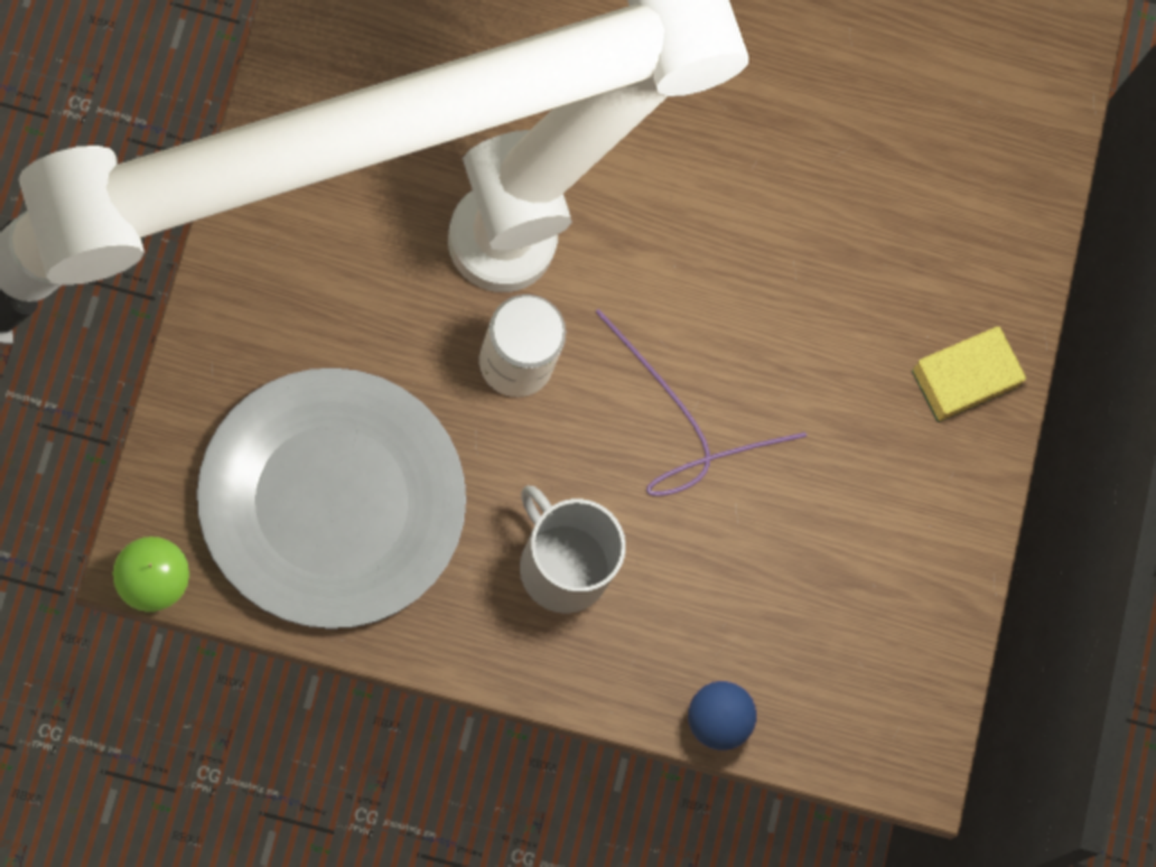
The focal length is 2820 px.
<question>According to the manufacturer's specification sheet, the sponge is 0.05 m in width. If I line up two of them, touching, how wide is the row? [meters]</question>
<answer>0.1 m</answer>
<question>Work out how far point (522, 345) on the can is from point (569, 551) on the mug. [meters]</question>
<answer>~0.17 m</answer>
